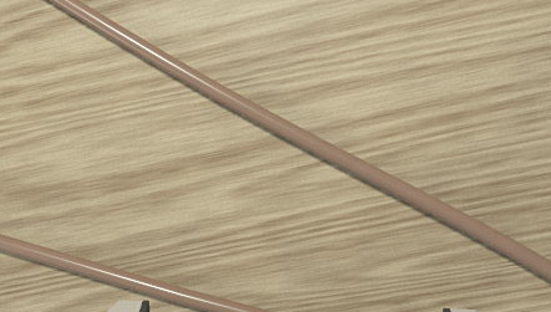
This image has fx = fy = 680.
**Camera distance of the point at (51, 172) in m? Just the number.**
0.22

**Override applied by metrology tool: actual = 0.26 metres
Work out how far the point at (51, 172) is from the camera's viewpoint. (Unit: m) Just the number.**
0.26

